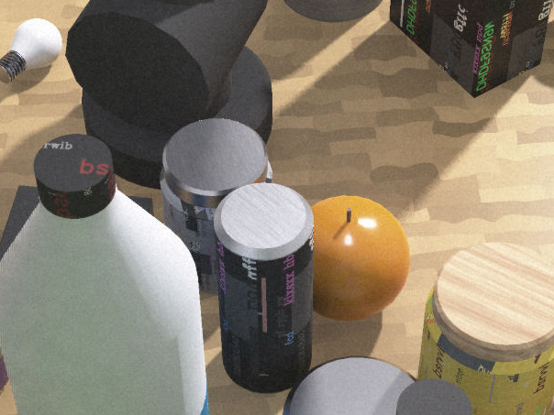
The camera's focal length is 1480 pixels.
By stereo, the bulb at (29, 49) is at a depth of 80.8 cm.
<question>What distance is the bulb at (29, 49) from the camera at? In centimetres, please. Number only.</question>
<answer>80.8</answer>
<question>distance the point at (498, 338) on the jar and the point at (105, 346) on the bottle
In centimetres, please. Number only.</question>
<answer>20</answer>
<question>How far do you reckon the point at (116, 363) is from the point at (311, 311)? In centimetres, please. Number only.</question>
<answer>19.9</answer>
